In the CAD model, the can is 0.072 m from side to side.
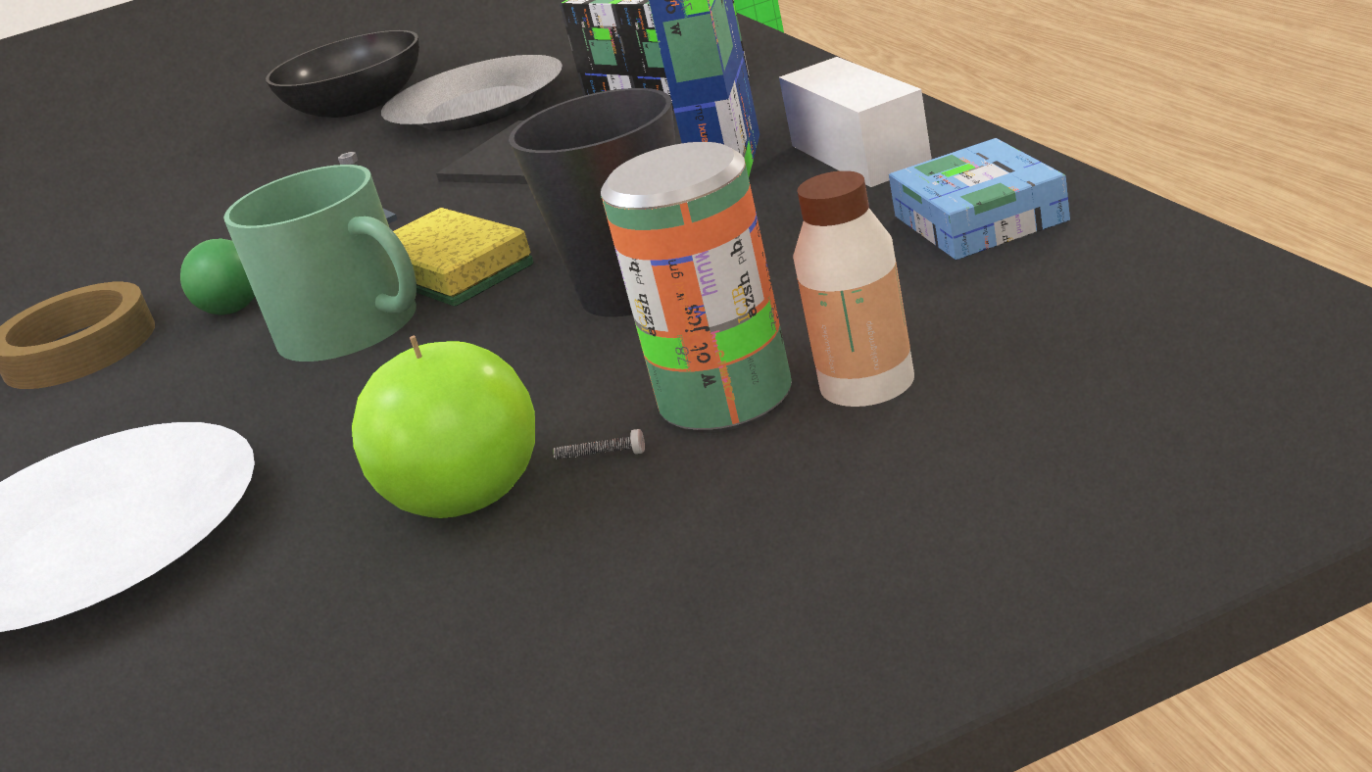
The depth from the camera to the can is 0.714 m.
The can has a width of 0.072 m.
